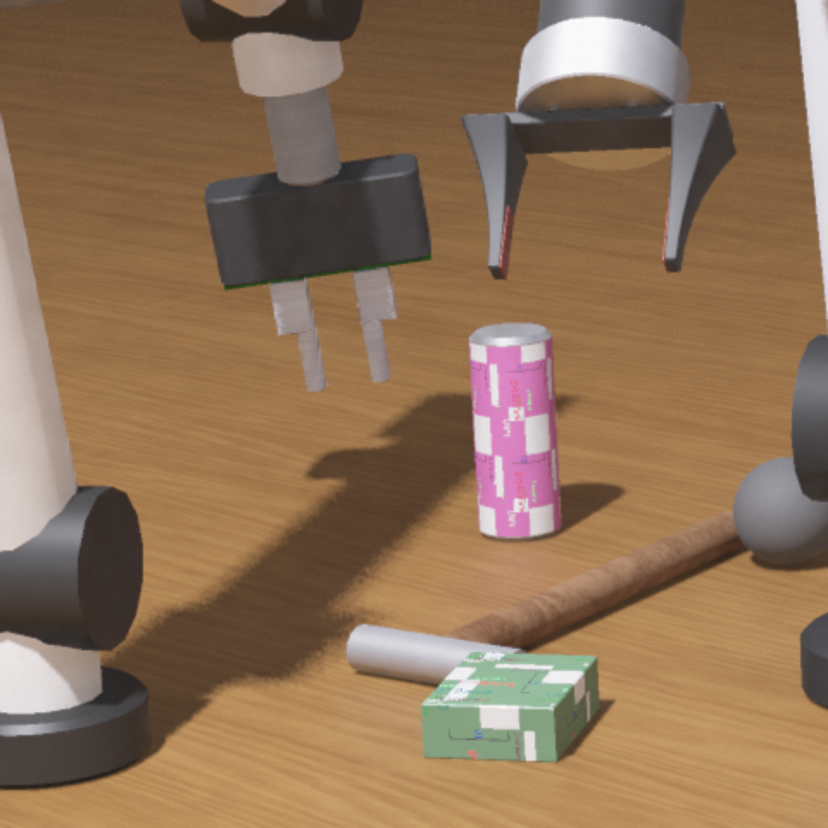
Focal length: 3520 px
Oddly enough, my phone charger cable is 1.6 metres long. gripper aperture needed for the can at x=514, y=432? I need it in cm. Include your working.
Depth ≈ 224.4 cm
Endpoints: (475, 434), (556, 430)
Size in pixels = √((556 - 475)² + (434 - 430)²) = 81 px
True size = depth · size in pixels / focal length = 224.4 · 81 / 3520 = 5.2 cm
